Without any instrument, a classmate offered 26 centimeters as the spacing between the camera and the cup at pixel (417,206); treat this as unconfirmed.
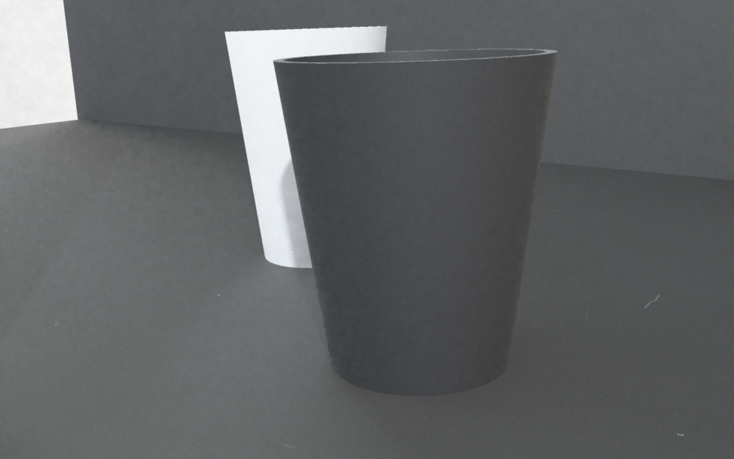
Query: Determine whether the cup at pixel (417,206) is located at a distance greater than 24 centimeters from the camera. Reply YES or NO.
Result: NO
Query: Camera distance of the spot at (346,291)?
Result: 22 centimeters
